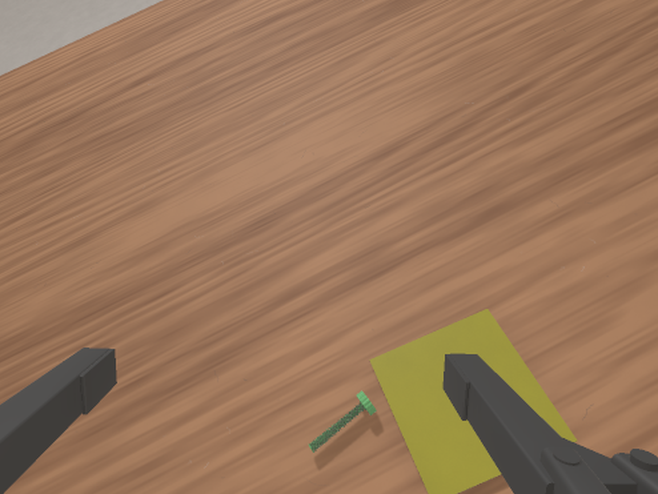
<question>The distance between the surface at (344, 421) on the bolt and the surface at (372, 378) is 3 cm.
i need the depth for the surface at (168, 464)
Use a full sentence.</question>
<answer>Relative to the camera, the surface at (168, 464) sits at a depth of 24 cm.</answer>
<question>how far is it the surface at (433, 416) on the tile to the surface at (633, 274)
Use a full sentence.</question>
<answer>Measured in 3D, the distance from the surface at (433, 416) on the tile to the surface at (633, 274) is 14 cm.</answer>
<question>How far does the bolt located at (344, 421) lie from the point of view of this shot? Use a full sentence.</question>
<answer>The z-distance from the camera to the bolt located at (344, 421) is 23 cm.</answer>
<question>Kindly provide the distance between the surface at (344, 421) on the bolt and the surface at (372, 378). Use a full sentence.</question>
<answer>Going straight from the surface at (344, 421) on the bolt to the surface at (372, 378) covers 3 cm.</answer>
